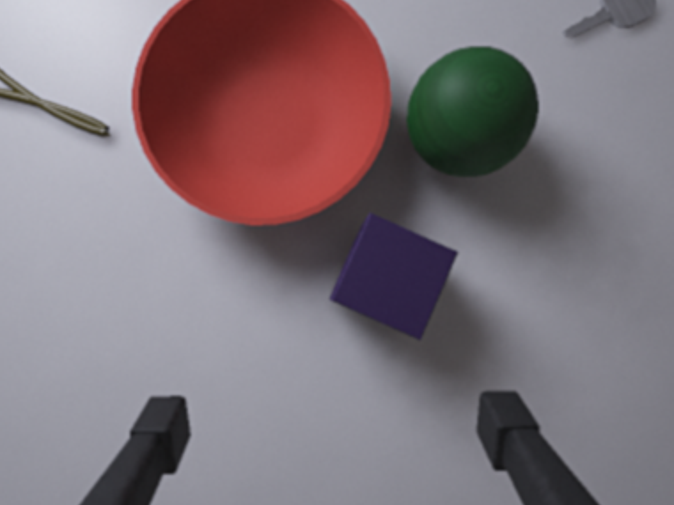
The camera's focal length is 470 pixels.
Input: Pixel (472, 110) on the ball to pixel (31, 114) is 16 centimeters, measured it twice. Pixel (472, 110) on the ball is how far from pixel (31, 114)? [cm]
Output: 16 centimeters
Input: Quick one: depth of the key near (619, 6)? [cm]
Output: 18 centimeters
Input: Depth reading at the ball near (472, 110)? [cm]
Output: 14 centimeters
